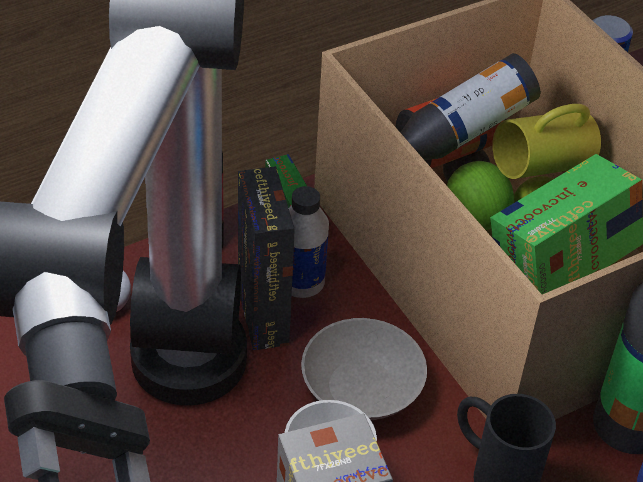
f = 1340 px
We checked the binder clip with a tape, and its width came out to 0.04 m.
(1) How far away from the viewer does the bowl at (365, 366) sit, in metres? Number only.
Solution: 1.43
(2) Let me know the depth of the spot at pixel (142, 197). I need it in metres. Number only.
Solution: 2.56
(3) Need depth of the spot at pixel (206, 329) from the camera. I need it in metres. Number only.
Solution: 1.32
